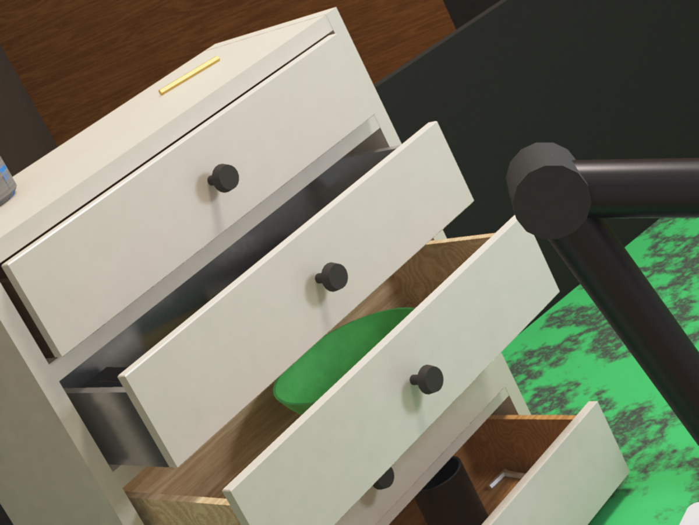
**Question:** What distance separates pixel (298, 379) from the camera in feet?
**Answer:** 5

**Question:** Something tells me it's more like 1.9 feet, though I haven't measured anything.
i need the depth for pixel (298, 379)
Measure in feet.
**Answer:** 5

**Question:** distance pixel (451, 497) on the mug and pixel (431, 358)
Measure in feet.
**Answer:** 0.8

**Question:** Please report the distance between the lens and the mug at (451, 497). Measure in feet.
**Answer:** 5.2

